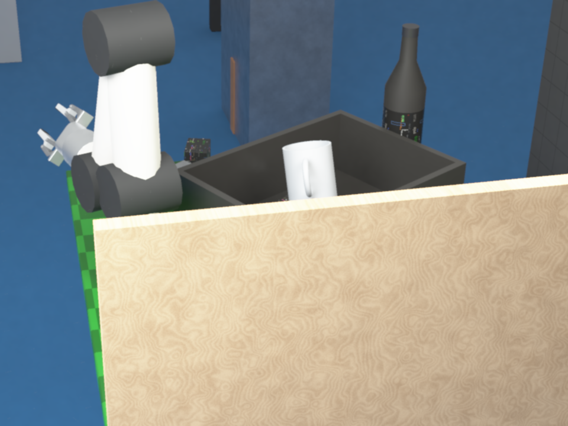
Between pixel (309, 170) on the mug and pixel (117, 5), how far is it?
3.97 m

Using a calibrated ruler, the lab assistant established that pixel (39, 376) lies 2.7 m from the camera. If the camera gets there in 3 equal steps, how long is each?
0.9 m

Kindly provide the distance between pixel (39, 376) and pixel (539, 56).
3.08 m

